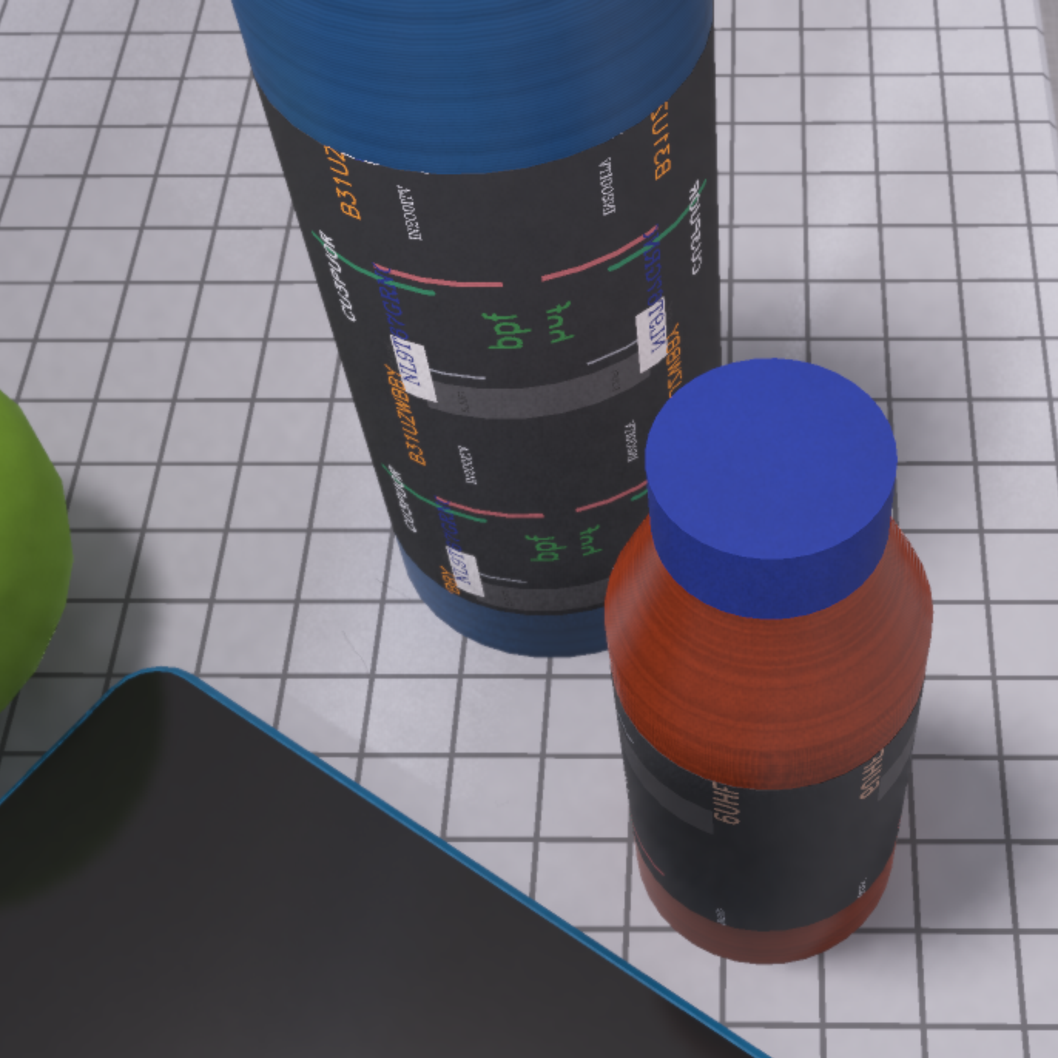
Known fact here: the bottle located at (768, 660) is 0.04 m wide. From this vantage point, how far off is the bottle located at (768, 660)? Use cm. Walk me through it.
Actual size: about 4.0 cm (from the question)
Endpoints: (613, 680), (928, 642)
Size in the image = sqrt((928 - 613)^2 + (680 - 642)^2) = 317 px
Focal length: about 1710 px
Distance = focal length * actual size / size in the image = 1710 * 4.0 / 317 = 21.6 cm
